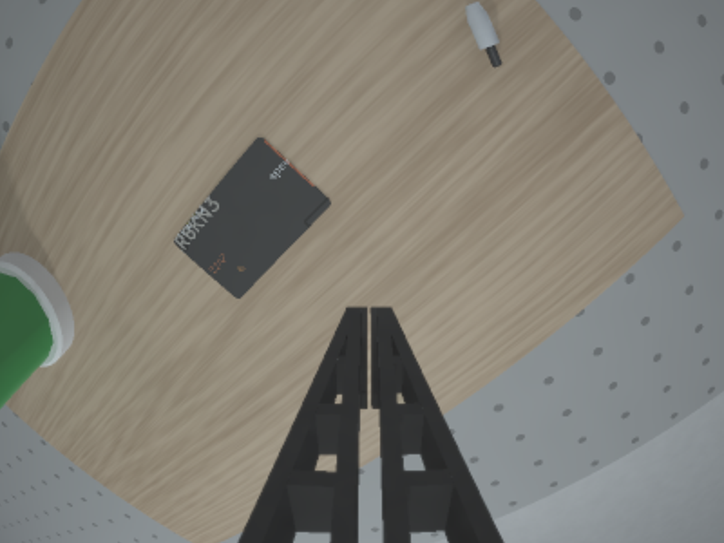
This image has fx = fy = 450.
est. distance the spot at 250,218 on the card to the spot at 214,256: 1.3 inches
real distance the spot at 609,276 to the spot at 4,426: 22.4 inches
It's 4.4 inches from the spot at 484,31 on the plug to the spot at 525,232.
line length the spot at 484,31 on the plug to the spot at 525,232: 4.4 inches
